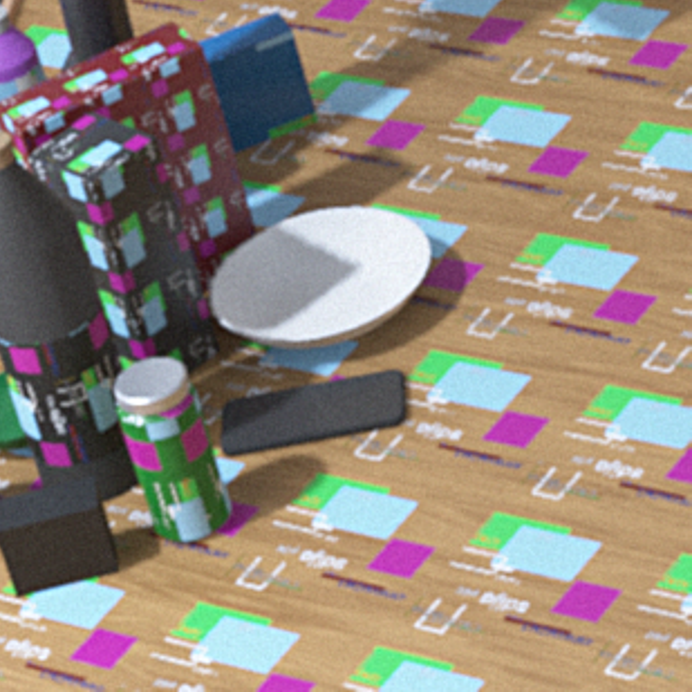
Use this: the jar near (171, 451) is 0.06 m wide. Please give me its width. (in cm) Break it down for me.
Physical span ≈ 6.0 cm (as stated)
There's nothing to calculate: the width is 6.0 cm.
